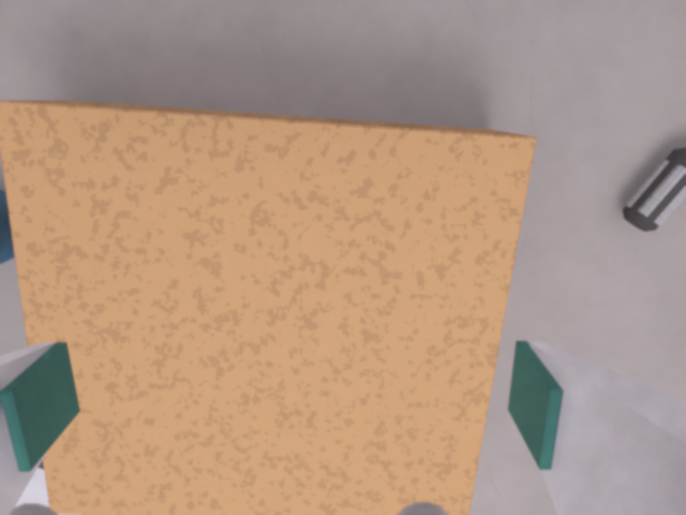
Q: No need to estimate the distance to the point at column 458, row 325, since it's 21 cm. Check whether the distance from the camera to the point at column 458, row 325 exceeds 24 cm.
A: No.
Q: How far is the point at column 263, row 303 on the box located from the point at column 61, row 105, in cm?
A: 10 cm.
